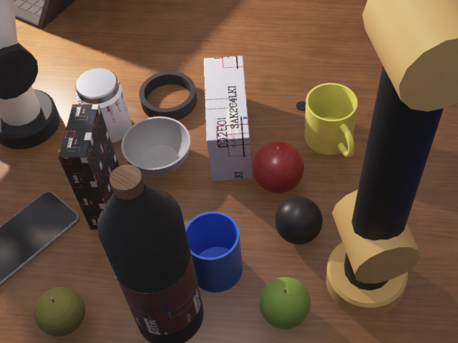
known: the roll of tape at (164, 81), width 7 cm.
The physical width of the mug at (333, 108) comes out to 6 cm.
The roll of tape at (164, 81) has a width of 7 cm.
